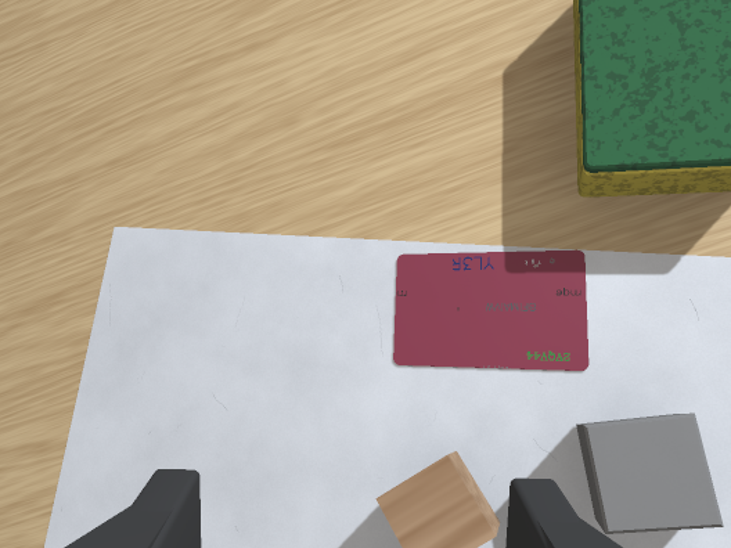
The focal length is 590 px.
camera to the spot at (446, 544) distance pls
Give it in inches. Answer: 8.9 in
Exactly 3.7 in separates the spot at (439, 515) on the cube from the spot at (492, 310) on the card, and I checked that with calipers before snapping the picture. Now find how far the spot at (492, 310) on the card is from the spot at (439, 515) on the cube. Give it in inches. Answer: 3.7 in
